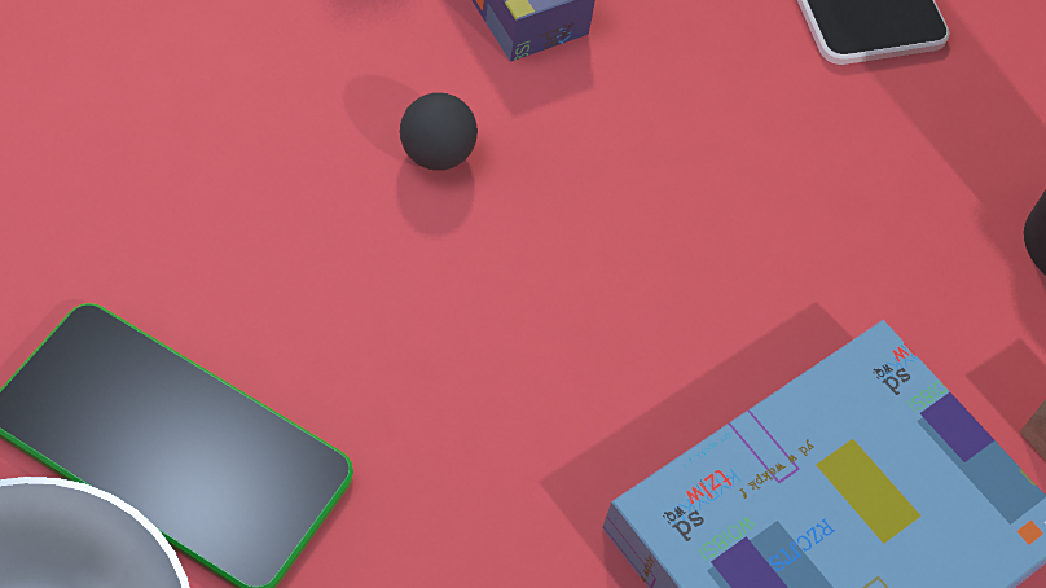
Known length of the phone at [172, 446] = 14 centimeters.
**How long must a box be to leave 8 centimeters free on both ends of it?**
30 centimeters

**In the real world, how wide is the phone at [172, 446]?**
approximately 6.3 centimeters

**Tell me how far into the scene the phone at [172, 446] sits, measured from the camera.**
approximately 65.2 centimeters

